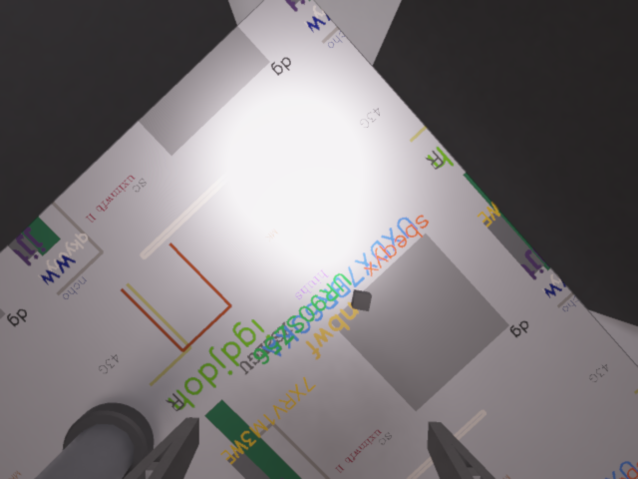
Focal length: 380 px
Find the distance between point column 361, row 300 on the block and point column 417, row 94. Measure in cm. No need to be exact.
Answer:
91 cm
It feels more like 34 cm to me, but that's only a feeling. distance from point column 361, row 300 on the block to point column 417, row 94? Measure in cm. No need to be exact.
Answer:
91 cm
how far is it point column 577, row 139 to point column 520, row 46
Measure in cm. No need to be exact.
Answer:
22 cm
